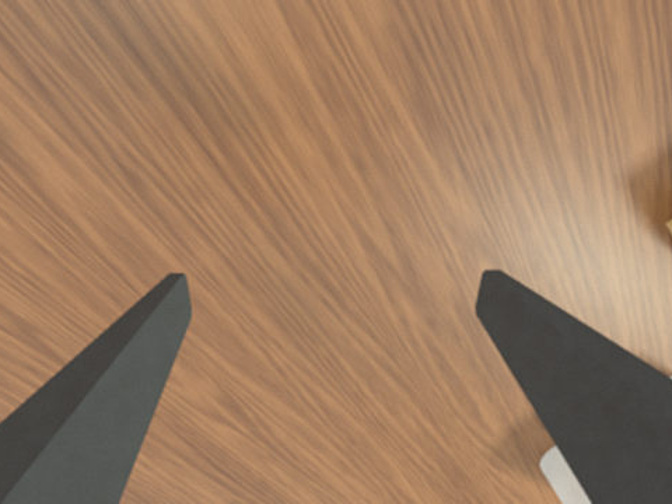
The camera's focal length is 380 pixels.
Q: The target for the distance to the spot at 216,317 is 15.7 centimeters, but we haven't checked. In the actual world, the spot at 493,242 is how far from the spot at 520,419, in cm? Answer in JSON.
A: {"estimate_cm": 15.7}
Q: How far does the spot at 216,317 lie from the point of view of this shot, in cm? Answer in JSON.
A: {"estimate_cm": 20.2}
